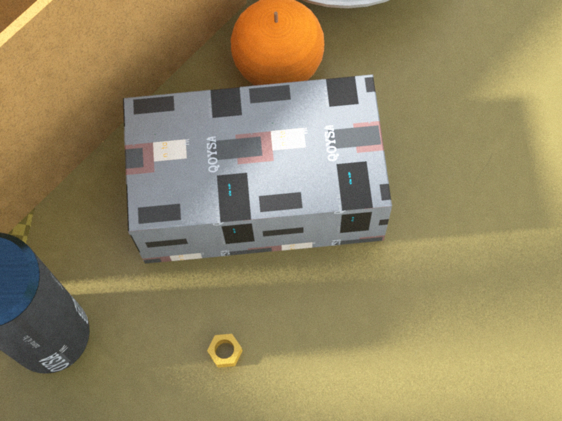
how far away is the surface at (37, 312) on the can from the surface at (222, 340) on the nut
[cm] 14
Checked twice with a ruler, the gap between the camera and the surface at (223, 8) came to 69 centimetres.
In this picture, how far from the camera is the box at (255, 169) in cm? 59
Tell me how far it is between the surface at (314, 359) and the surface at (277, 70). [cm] 19
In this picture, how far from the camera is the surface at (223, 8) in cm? 69
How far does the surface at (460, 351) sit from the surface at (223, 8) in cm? 29
